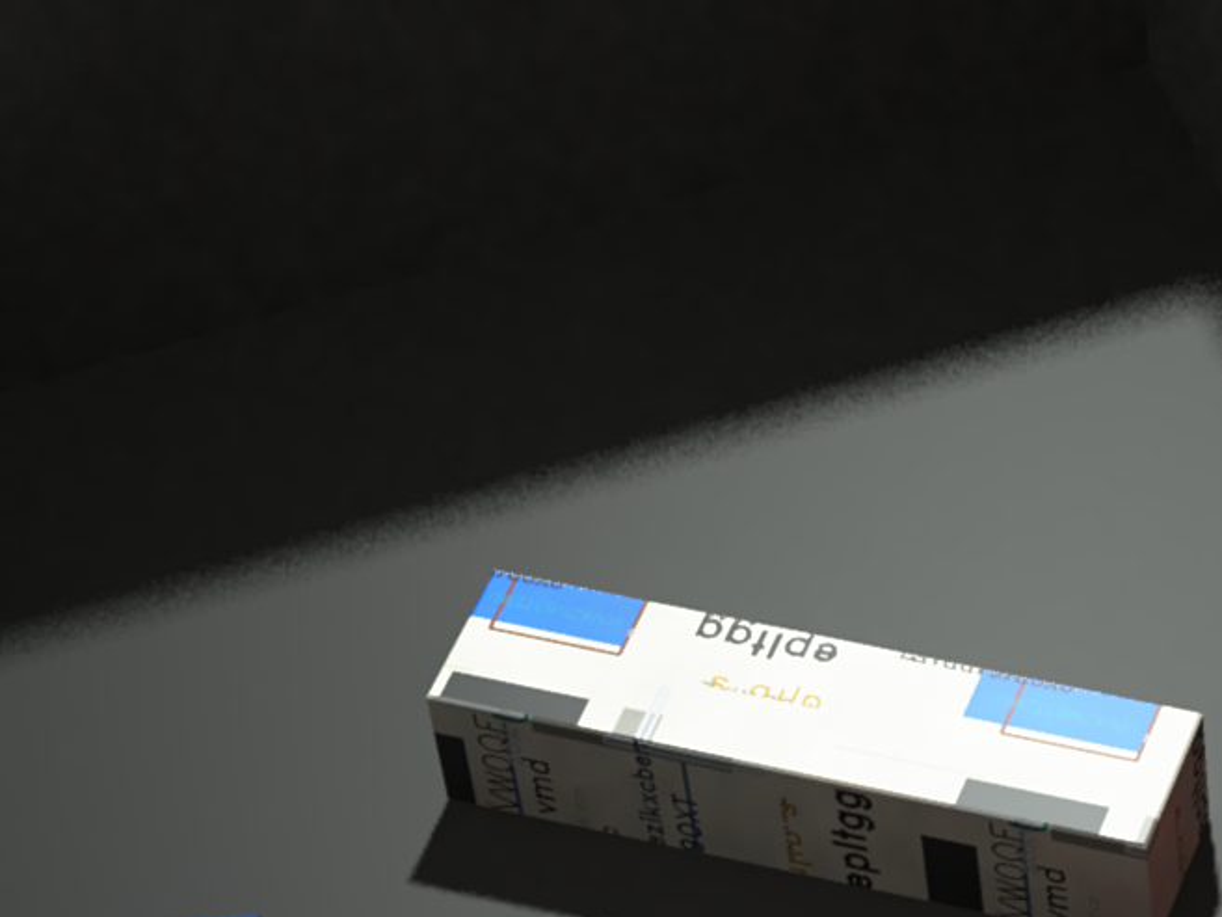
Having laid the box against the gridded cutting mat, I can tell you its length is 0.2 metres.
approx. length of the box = 0.2 metres
